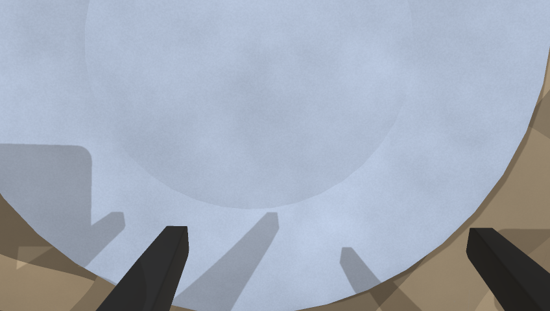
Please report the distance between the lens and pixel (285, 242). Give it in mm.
approximately 242mm
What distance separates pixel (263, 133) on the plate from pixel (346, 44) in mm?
approximately 58mm
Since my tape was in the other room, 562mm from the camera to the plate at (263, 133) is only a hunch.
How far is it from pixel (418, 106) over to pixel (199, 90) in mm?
approximately 105mm
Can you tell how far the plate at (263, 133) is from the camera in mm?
approximately 226mm
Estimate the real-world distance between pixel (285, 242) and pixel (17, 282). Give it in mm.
approximately 150mm
